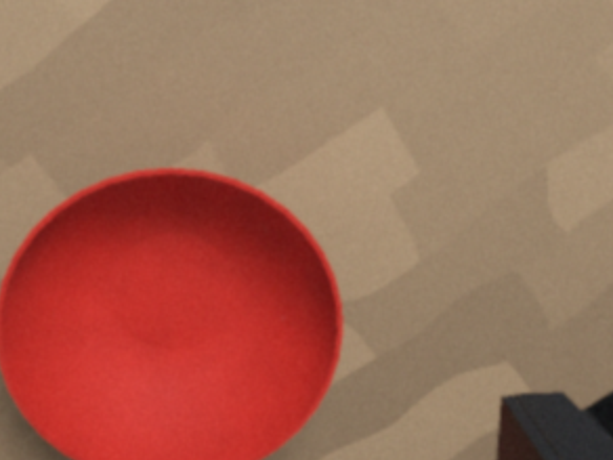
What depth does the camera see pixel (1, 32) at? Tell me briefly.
Roughly 39.4 centimeters.
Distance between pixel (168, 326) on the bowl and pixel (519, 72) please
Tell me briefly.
~25 centimeters
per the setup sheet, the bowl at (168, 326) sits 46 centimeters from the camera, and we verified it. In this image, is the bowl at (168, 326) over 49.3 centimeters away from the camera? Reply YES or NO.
NO
